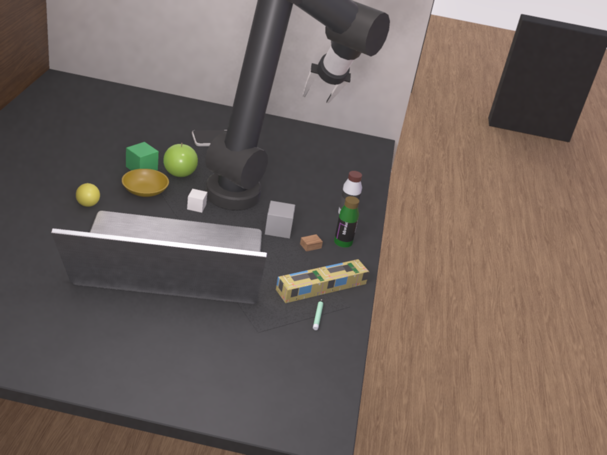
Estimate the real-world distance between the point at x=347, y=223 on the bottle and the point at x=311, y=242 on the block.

0.09m.

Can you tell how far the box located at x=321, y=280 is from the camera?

1.5m.

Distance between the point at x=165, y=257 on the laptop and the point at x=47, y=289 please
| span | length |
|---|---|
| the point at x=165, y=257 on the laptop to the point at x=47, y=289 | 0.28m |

0.28m.

